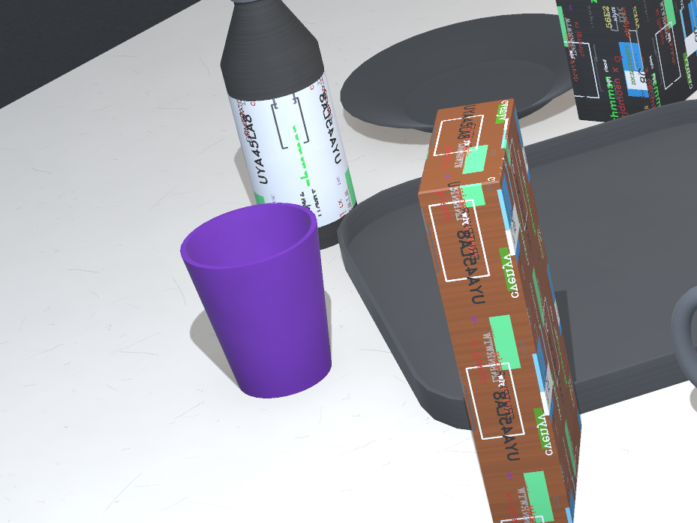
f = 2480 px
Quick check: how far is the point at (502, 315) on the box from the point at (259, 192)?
40.8 centimetres.
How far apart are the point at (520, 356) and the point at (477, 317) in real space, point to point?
2.8 centimetres.
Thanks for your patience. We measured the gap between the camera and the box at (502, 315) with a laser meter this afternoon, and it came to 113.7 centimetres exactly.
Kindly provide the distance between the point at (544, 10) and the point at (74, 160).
35.8 centimetres.
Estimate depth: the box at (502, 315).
113.7 centimetres.
